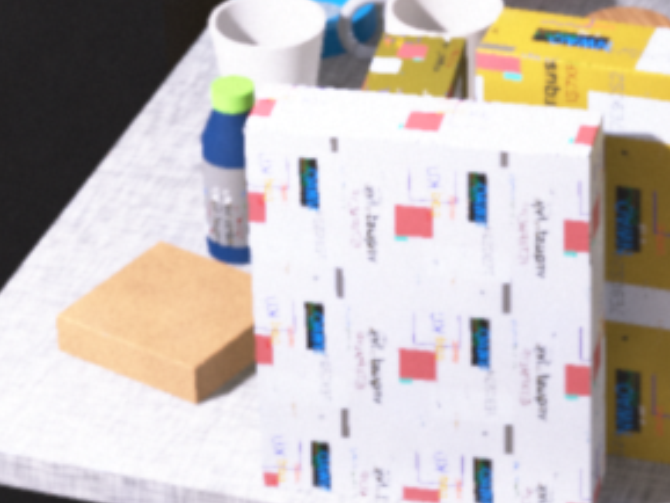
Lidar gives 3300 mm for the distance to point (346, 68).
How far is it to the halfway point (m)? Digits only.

1.65

